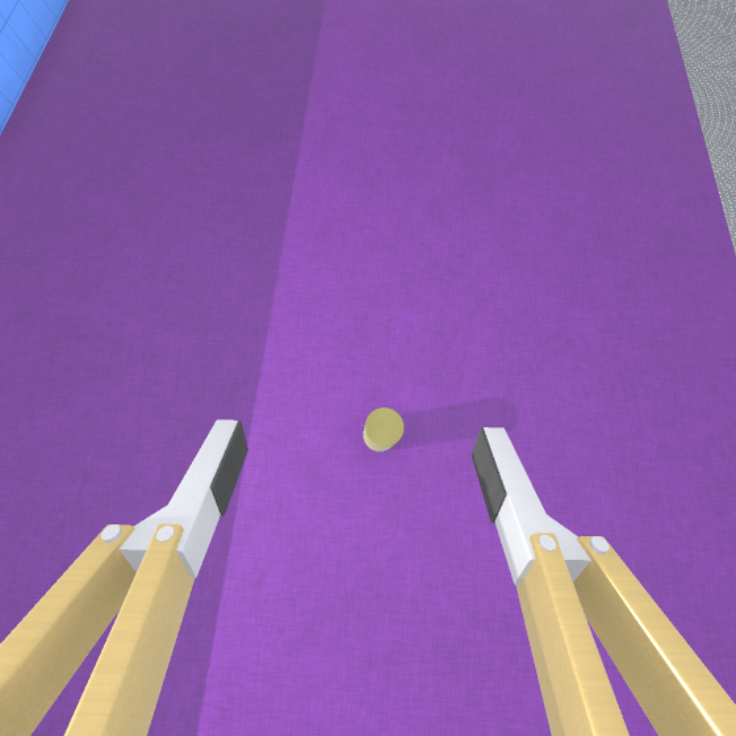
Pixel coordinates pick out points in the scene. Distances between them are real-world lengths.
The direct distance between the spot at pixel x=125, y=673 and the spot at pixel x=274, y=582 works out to 35.6 cm.
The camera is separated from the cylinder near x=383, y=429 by 36.1 cm.
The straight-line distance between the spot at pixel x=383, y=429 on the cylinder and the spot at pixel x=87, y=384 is 37.6 cm.
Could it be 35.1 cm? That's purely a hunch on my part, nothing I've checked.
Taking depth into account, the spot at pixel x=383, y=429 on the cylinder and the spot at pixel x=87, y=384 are 37.6 cm apart.
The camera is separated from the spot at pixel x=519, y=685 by 36.5 cm.
